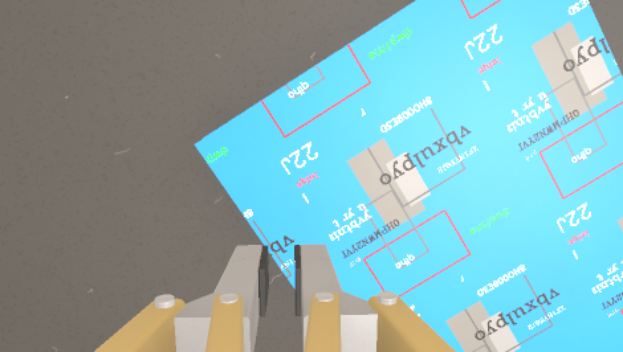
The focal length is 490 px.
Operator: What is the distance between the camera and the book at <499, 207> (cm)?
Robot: 20.1
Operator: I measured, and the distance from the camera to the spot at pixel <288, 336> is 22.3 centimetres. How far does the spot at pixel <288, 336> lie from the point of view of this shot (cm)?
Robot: 22.3
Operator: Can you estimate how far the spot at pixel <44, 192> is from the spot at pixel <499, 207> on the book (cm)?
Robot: 18.5
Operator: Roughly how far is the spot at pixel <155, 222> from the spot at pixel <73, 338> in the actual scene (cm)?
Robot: 6.6
